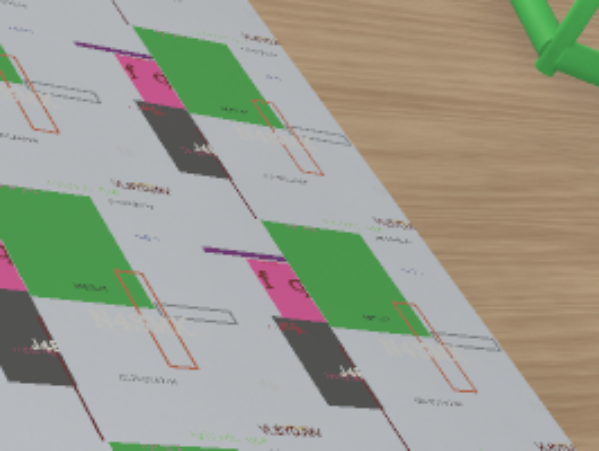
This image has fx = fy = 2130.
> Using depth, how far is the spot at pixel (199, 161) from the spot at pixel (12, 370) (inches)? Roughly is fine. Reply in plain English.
I get 3 in.
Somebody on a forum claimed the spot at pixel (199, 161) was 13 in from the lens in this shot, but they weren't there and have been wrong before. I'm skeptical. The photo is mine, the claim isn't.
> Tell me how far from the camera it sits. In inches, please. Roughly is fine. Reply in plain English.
It's about 14 in away.
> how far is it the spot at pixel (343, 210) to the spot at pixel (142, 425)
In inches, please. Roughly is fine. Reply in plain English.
Around 4 in, point to point.
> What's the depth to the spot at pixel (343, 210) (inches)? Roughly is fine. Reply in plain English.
It's 14 in away.
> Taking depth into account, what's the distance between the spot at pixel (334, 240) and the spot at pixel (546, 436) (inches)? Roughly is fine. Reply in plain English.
Around 2 in, point to point.
